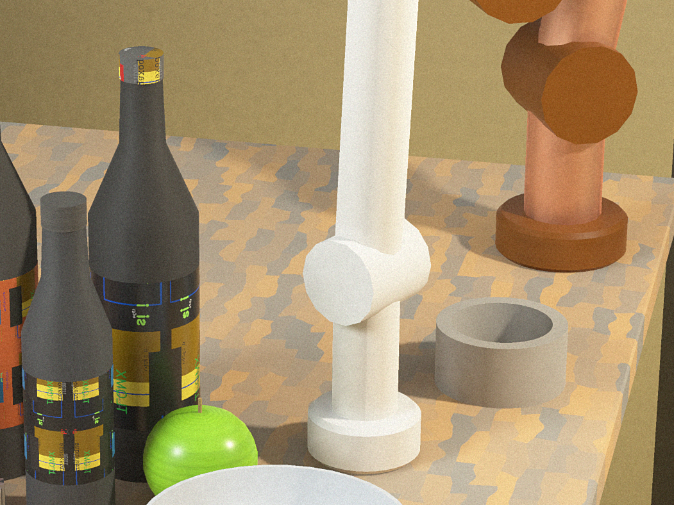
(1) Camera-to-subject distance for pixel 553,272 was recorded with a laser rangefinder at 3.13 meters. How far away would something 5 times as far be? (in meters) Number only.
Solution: 15.65
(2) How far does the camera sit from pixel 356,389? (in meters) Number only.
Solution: 2.63
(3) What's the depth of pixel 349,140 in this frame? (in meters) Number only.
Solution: 2.54
